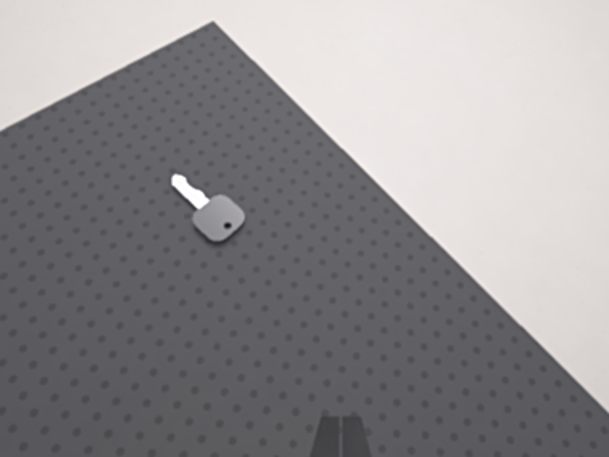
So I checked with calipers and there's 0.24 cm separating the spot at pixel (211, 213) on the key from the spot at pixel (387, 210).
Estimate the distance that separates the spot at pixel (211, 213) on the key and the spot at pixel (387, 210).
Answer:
I think there's been a mix-up: it looks like 9.1 cm, not 0.24 cm.
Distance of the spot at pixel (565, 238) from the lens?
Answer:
I'd estimate 101.5 cm.
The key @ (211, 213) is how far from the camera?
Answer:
Roughly 25.6 cm from the viewpoint.
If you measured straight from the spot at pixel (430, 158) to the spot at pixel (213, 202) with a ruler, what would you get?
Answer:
My estimate is 90.8 cm.
